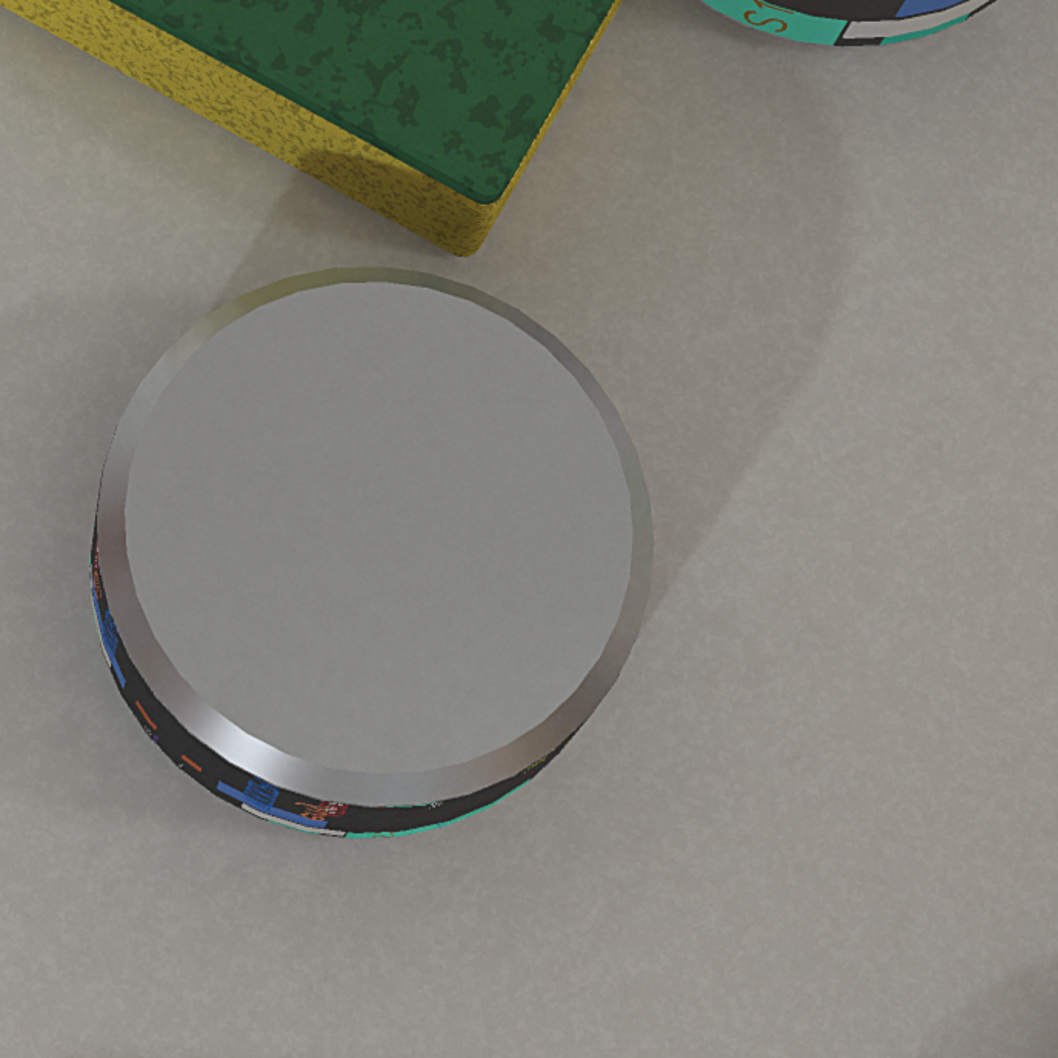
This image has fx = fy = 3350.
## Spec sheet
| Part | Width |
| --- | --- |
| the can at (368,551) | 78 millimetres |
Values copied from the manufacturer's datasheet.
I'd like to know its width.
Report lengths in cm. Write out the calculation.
Physical size = 7.8 cm (as stated)
There's nothing to calculate: the width is 7.8 cm.
